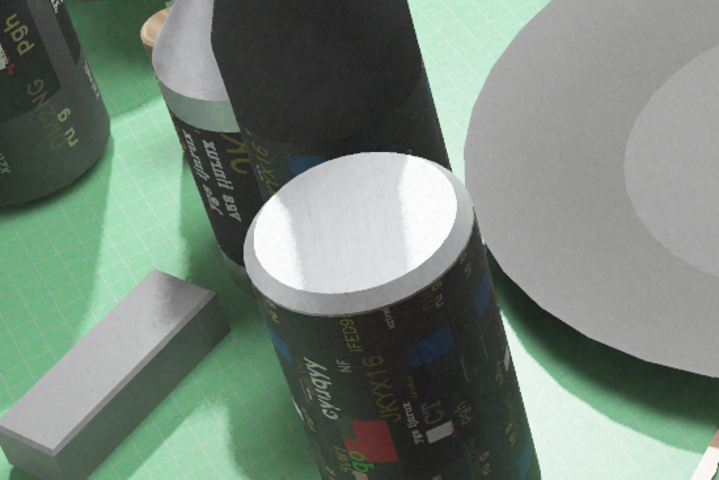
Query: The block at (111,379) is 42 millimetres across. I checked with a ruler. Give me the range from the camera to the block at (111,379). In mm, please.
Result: 915
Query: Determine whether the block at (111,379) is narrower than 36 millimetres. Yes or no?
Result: No
